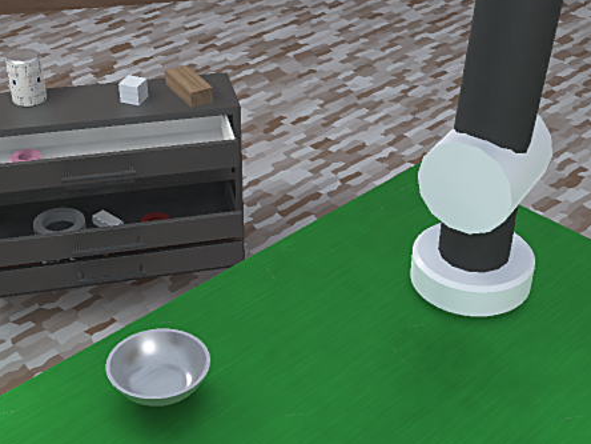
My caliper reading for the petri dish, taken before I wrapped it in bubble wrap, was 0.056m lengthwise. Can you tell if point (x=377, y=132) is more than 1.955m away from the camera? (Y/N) Y
